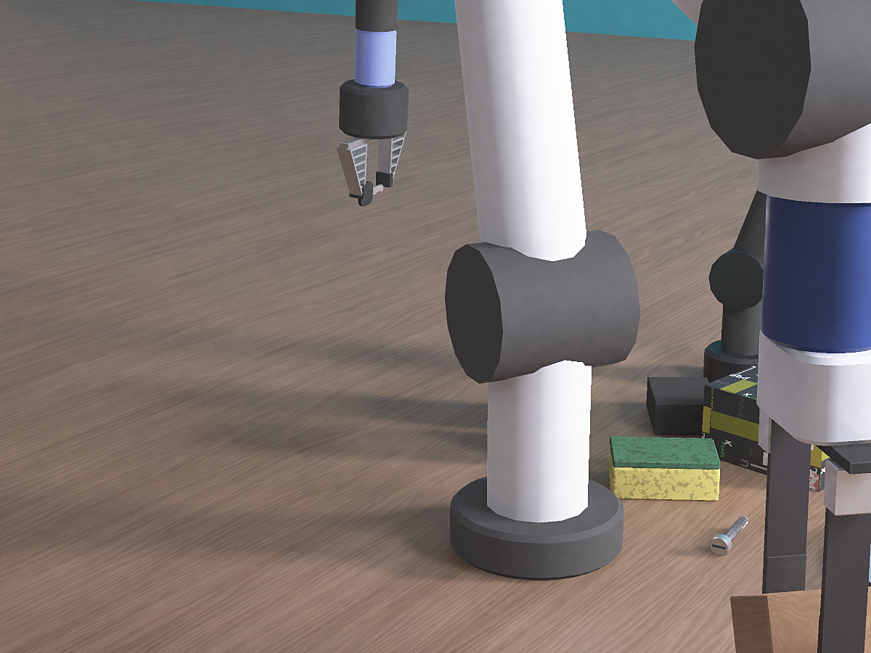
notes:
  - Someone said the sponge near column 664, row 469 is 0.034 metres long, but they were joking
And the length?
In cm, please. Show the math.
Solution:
Distance ≈ 124.9 cm
Endpoints: (609, 467), (718, 470)
Size in the image = √((718 - 609)² + (470 - 467)²) = 109 px
Focal length ≈ 1560 px
Physical size = distance · size in the image / focal length = 124.9 · 109 / 1560 = 8.7 cm
